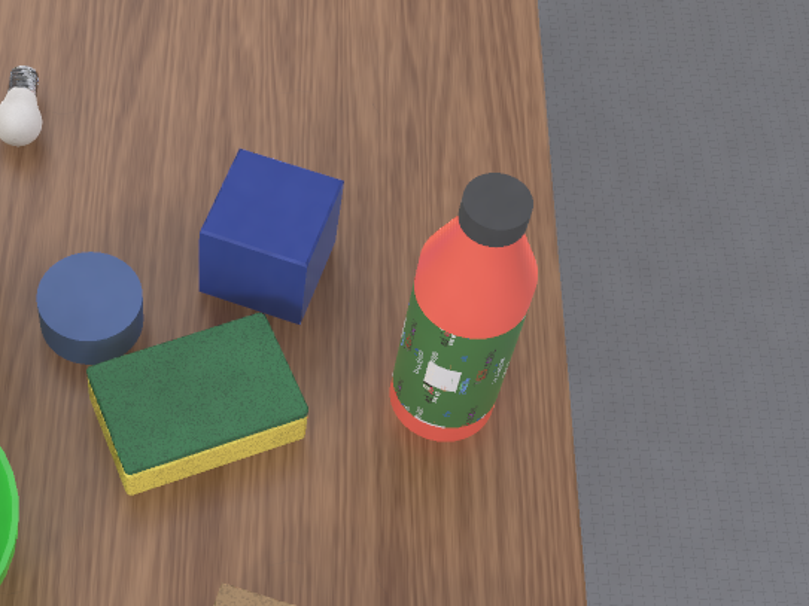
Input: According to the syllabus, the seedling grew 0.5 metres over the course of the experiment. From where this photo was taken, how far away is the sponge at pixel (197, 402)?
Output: About 0.781 metres.
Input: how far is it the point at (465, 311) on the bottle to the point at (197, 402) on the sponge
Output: roughly 0.15 metres
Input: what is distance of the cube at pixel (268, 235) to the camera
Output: Looks like 0.797 metres.
